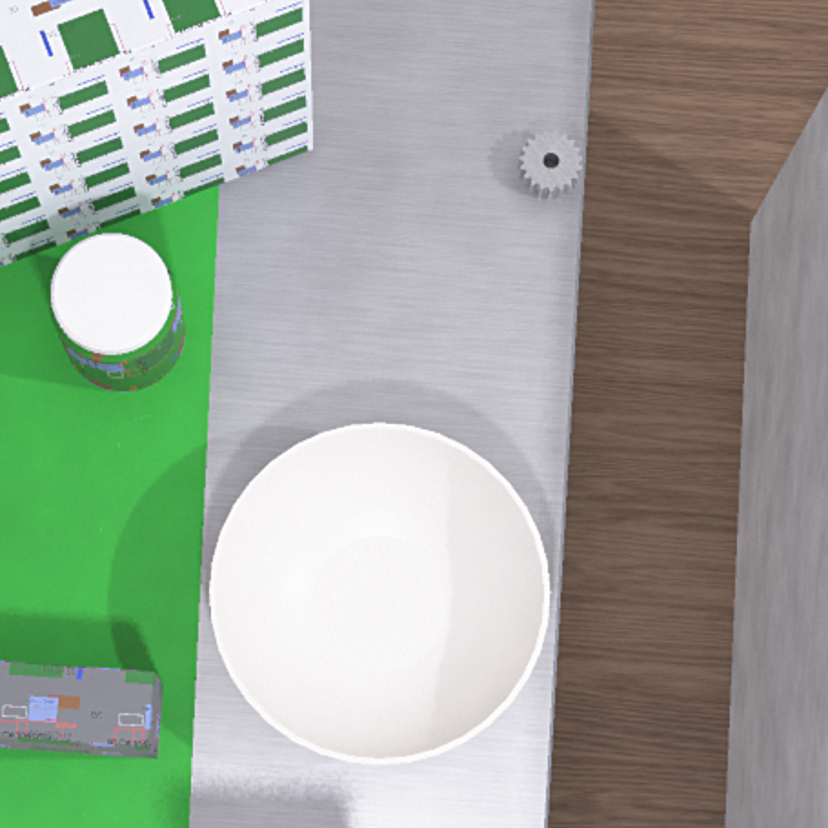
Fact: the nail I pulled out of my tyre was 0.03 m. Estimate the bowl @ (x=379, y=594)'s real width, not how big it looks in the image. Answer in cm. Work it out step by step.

Depth ≈ 158.8 cm
Edges: (259, 473), (500, 714)
Size in pixels = √((500 - 259)² + (714 - 473)²) = 341 px
Focal length ≈ 2960 px
Actual size = depth · size in pixels / focal length = 158.8 · 341 / 2960 = 18.3 cm
